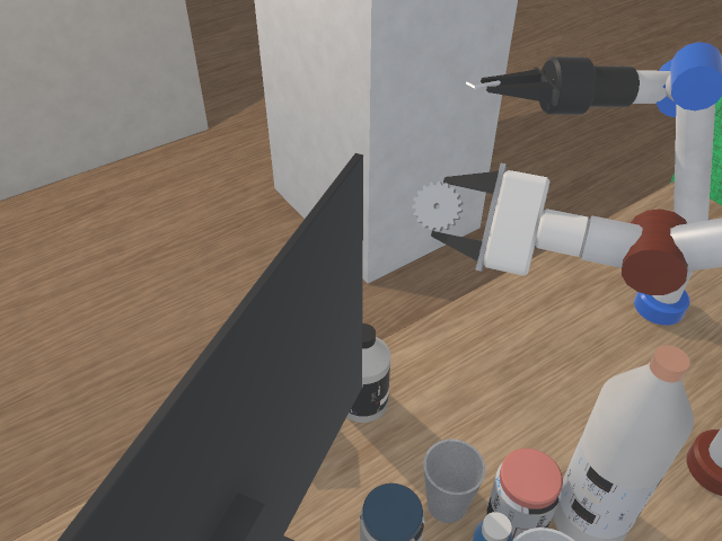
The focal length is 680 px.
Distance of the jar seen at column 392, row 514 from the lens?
It's about 0.716 metres away.

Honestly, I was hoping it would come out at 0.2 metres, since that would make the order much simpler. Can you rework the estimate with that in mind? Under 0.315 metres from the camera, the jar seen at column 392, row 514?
no

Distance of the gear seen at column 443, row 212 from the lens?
Around 0.746 metres.

